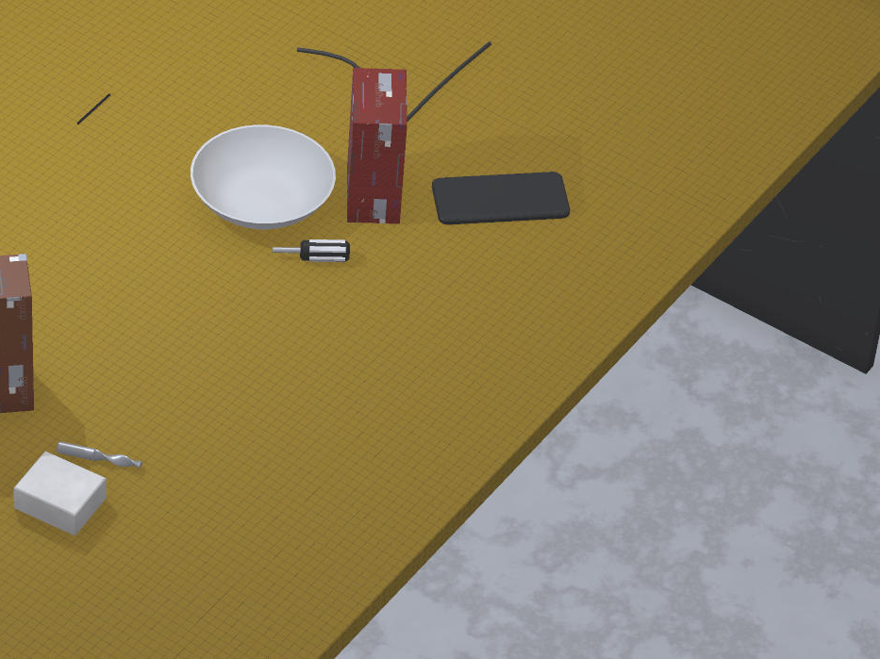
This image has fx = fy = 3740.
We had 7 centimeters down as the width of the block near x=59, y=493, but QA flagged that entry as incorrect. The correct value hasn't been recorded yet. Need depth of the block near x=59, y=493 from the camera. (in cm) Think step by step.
True size ≈ 8.4 cm
Edges: (24, 476), (96, 509)
Size in pixels = √((96 - 24)² + (509 - 476)²) = 79 px
Depth = focal length · true size / size in pixels = 3740 · 8.4 / 79 = 397.7 cm
